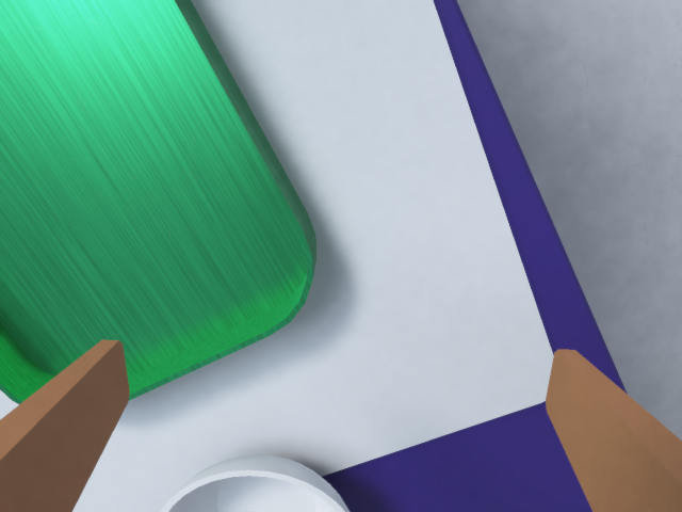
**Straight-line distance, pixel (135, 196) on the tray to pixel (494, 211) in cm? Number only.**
14.6

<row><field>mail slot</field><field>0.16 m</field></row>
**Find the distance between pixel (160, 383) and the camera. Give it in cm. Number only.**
22.3

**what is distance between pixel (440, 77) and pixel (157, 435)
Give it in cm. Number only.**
20.8

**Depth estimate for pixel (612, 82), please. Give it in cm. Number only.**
84.9

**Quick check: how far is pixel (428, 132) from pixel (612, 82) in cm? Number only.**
78.3

